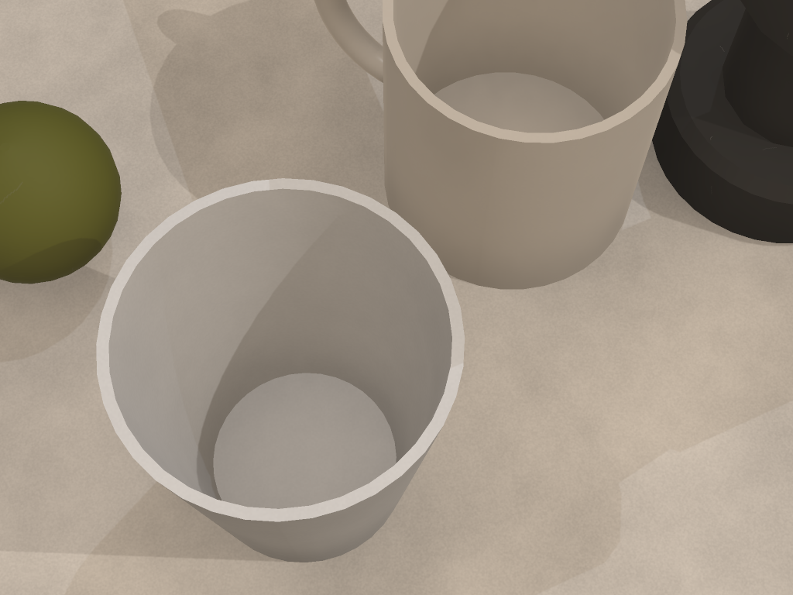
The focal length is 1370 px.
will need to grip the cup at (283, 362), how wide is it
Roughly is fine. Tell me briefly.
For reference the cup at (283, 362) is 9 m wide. Roughly 9 cm. The 9 m figure must have the wrong number or unit.
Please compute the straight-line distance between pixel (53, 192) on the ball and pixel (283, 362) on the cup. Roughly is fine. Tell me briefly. My estimate is 9 cm.
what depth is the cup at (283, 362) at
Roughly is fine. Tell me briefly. I'd estimate 42 cm.
